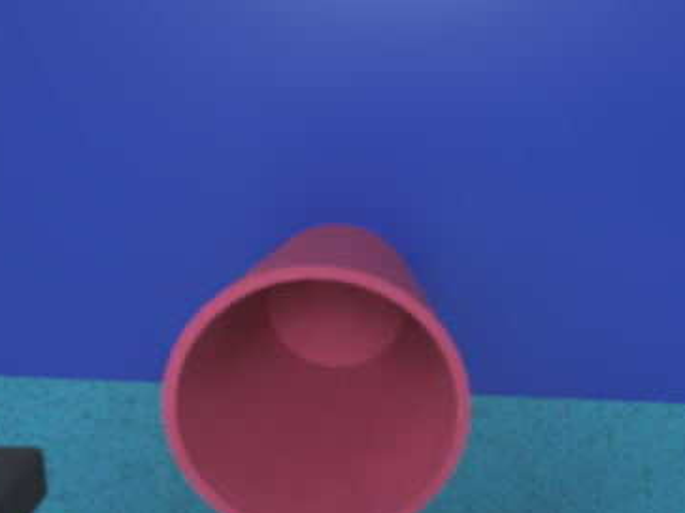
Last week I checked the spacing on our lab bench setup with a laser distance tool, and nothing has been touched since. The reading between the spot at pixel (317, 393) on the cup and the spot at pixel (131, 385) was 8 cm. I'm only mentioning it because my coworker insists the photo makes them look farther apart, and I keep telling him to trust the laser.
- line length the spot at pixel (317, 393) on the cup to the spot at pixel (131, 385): 8 cm
